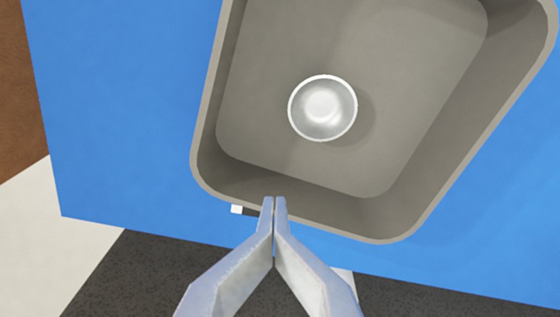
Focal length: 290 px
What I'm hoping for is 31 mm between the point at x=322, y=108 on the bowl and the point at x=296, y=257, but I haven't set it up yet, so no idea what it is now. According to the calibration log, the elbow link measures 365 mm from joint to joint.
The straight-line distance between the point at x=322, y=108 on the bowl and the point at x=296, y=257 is 280 mm.
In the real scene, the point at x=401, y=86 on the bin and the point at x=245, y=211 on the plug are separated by 263 mm, point to point.
